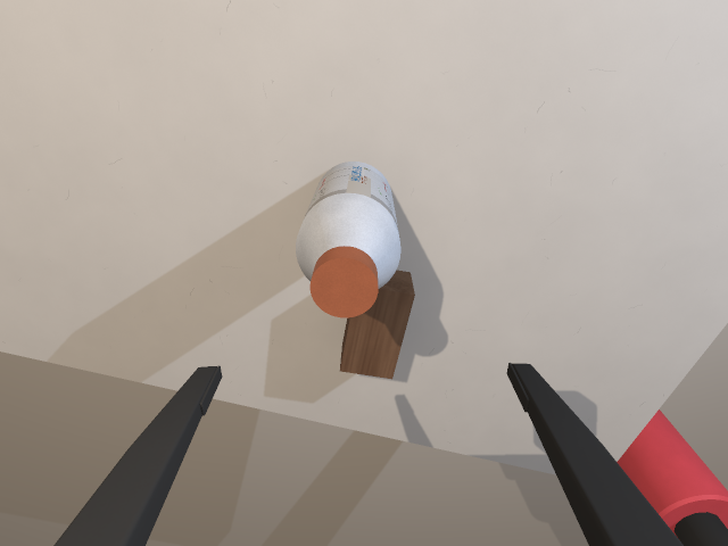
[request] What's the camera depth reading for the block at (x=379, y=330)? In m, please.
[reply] 0.315 m.
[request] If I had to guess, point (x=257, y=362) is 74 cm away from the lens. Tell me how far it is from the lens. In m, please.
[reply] 0.374 m.
